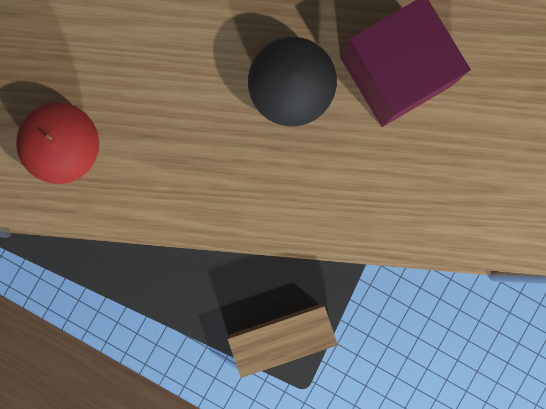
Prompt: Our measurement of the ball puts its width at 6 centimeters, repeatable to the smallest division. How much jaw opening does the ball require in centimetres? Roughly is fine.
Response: According to the information above, 6 centimeters.

